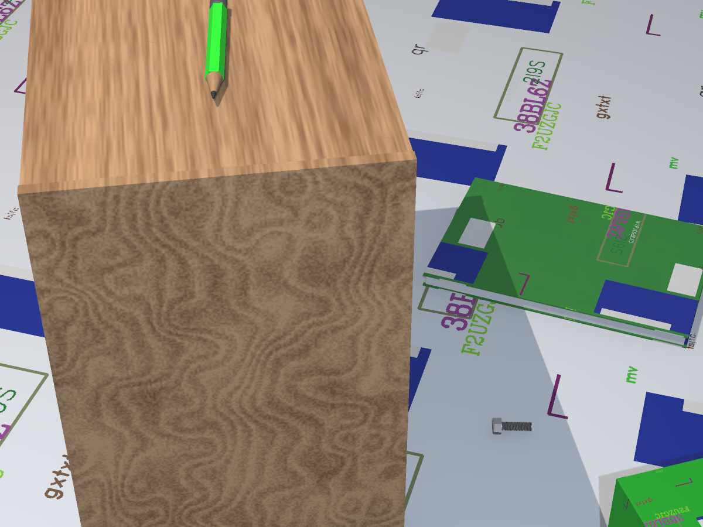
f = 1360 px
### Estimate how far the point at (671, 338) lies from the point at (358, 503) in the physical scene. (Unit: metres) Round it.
In the real scene, the point at (358, 503) and the point at (671, 338) are separated by 0.28 meters, point to point.

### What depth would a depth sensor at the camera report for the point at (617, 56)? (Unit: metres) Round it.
The distance from the camera to the point at (617, 56) is 1.22 meters.

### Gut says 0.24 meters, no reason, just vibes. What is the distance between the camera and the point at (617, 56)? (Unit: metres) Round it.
The z-distance from the camera to the point at (617, 56) is 1.22 meters.

